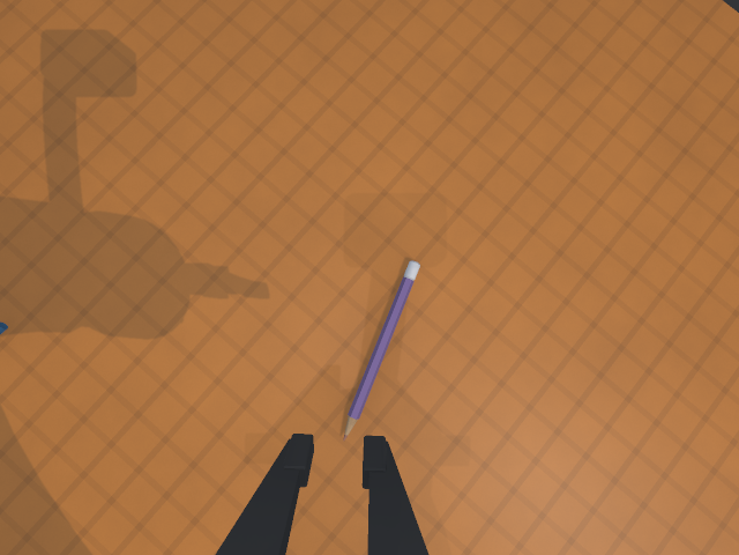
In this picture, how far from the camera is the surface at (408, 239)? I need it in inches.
9.5
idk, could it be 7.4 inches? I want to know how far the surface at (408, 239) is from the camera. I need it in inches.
9.5
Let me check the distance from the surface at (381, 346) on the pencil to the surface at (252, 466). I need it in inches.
4.1
